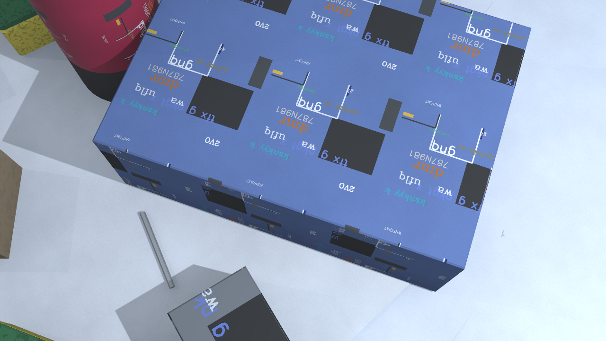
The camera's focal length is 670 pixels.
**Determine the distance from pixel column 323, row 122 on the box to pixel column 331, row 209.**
0.045 metres

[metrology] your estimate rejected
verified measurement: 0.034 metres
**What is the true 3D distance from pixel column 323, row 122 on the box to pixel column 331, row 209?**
0.034 metres

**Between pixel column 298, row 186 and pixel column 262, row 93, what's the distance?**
0.04 metres

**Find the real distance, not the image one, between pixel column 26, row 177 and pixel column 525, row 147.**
0.227 metres

